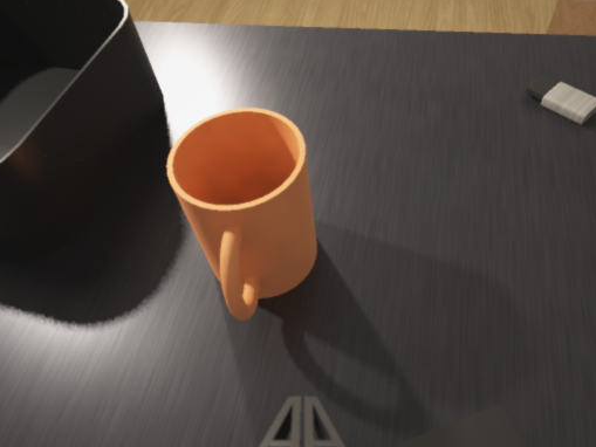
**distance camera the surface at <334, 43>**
approx. 49.2 cm

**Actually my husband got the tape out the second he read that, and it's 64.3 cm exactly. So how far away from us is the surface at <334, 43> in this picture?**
64.3 cm

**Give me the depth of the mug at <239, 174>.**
approx. 43.6 cm

